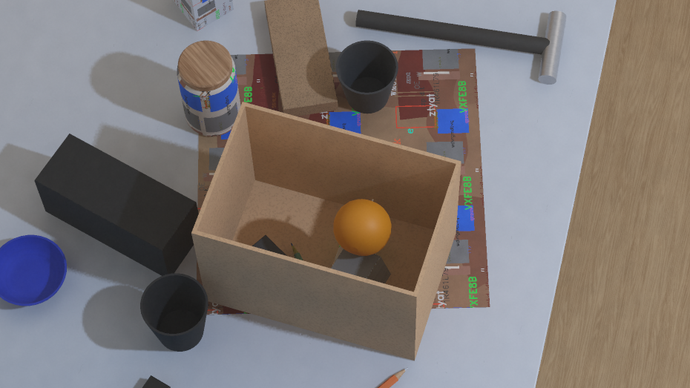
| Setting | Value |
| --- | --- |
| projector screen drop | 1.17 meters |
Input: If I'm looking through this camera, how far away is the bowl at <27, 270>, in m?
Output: Depth: 2.68 meters.
